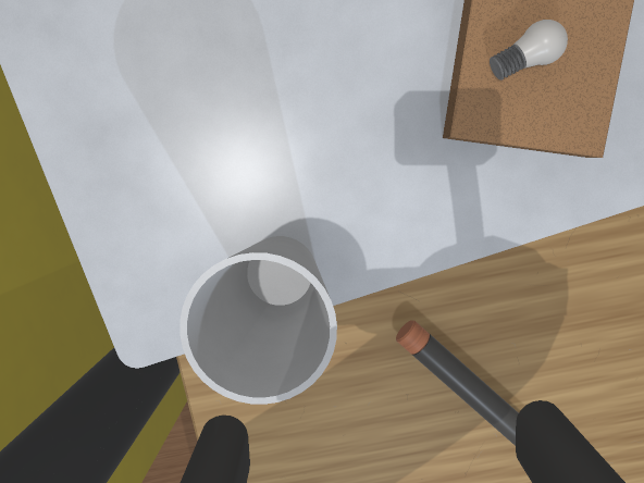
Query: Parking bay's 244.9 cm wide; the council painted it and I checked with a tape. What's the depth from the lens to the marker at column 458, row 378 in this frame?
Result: 33.7 cm
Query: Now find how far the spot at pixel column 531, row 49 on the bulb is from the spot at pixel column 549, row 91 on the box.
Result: 3.3 cm
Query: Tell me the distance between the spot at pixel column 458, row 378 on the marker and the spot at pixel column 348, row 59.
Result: 20.3 cm
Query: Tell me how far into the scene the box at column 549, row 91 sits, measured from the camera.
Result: 30.5 cm
